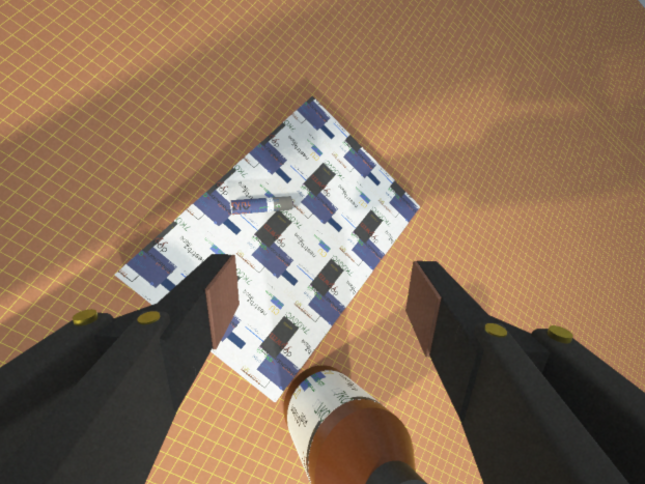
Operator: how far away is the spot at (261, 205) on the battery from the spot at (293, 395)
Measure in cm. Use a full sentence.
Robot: Measured point to point, the spot at (261, 205) on the battery and the spot at (293, 395) are 13.5 cm apart.
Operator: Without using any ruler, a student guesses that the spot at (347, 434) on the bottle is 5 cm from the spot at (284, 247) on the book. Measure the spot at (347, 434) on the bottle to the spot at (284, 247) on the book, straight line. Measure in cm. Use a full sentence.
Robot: From the spot at (347, 434) on the bottle to the spot at (284, 247) on the book it is 12.5 cm.
